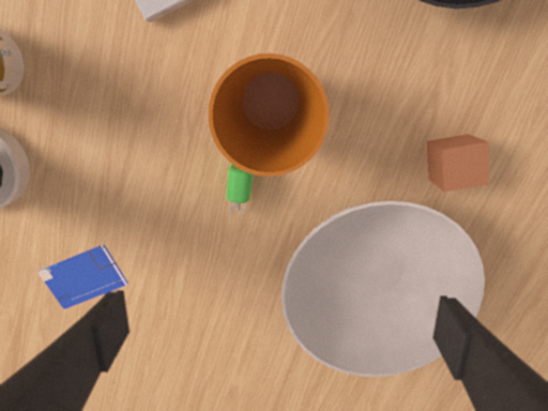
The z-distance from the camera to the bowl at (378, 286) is 450 millimetres.
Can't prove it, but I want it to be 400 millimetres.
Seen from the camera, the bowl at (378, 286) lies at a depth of 450 millimetres.
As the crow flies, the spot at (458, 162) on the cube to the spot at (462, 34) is 115 millimetres.
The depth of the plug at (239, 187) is 376 millimetres.
